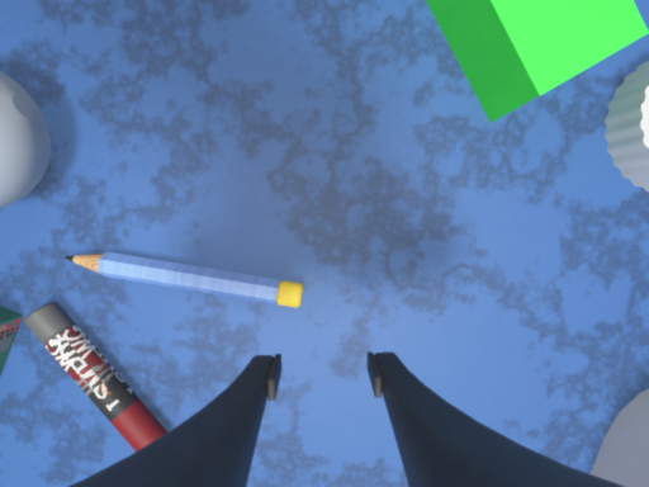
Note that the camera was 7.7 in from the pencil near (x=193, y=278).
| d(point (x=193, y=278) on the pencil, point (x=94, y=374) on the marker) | 3 in |
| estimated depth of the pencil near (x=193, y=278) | 7.7 in |
